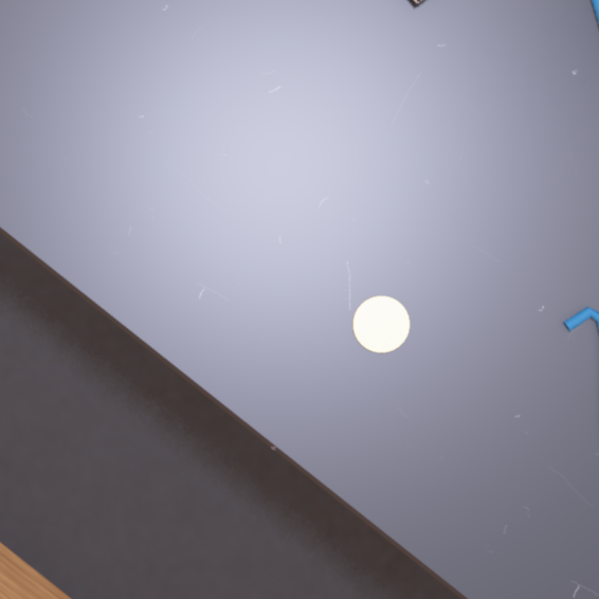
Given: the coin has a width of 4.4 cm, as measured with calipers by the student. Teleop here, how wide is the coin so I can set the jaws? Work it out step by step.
Real size = 4.4 cm (as stated)
Answer: 4.4 cm
